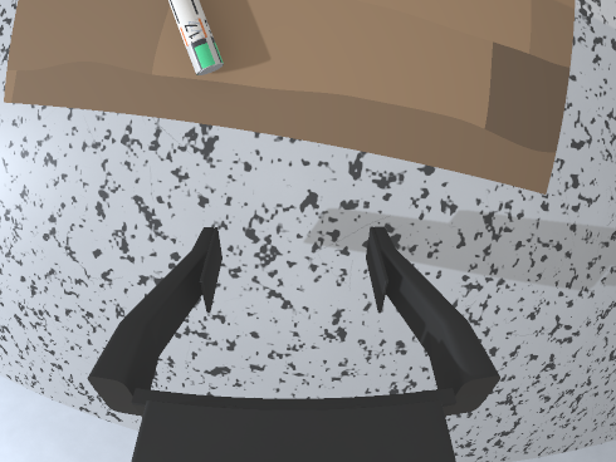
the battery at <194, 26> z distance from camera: 0.148 meters
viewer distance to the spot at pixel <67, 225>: 0.195 meters
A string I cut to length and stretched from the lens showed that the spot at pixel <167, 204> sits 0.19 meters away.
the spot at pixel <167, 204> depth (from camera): 0.19 meters
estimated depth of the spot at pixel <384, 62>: 0.165 meters
